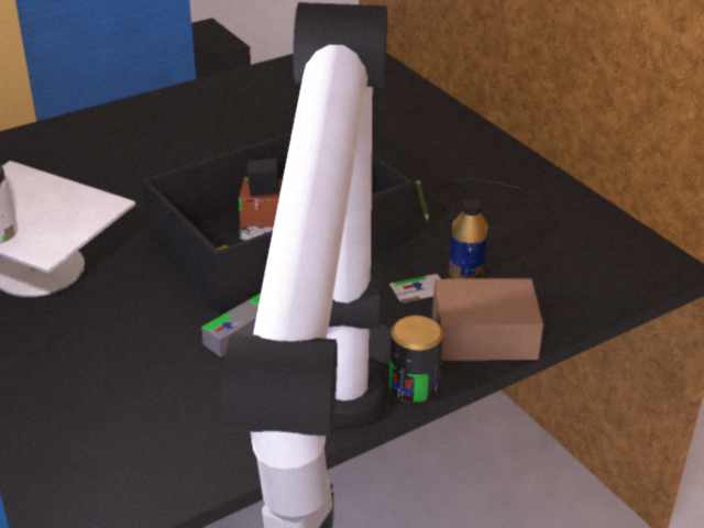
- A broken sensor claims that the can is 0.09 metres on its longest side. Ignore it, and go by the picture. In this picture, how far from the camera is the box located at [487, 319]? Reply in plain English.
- The distance between the lens and the box located at [487, 319] is 1.69 metres.
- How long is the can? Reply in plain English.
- The span of the can along its longest direction is 0.13 metres.
